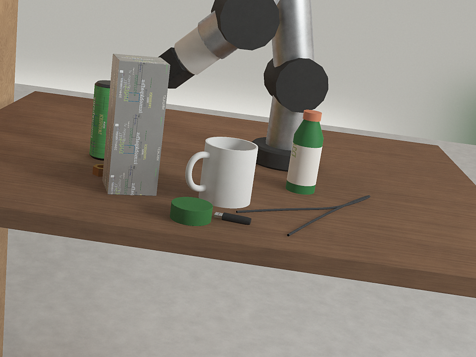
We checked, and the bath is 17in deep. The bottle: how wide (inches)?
1.9in
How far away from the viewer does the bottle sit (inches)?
46.6in
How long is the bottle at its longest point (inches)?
5.5in
